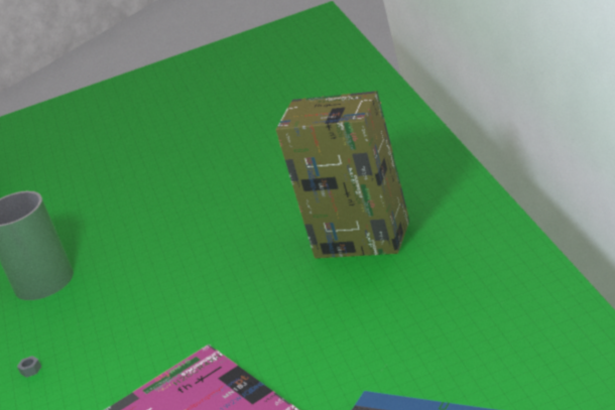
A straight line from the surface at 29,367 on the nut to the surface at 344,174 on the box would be 1.2 feet long.
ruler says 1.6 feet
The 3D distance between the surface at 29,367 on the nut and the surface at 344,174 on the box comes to 1.6 feet.
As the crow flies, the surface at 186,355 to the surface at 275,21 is 3.4 feet.
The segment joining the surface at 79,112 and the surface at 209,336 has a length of 2.8 feet.
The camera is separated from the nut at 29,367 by 5.6 feet.
